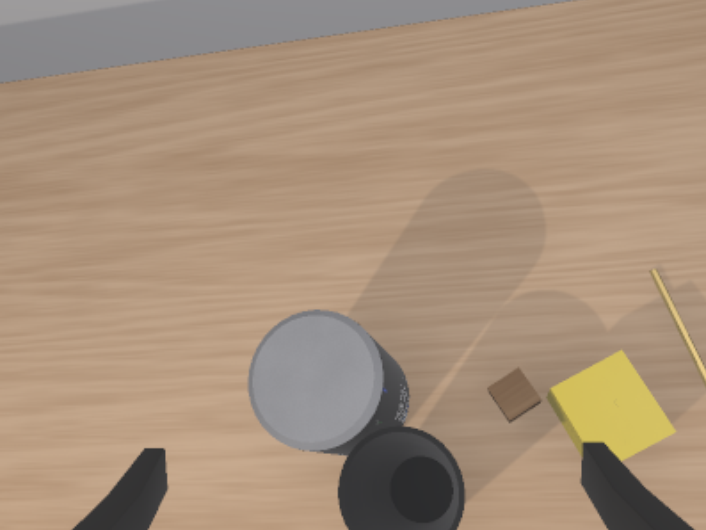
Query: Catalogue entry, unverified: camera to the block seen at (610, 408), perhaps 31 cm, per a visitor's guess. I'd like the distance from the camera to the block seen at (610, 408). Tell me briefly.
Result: That's 39.2 cm.
